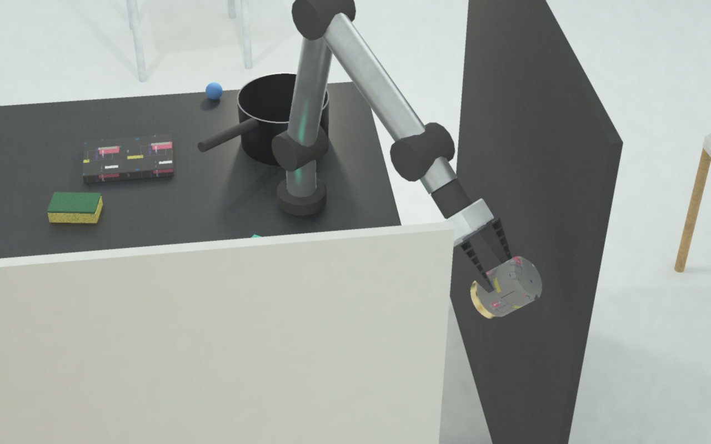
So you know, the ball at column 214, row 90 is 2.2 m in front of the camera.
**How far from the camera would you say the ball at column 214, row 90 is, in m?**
2.2 meters.

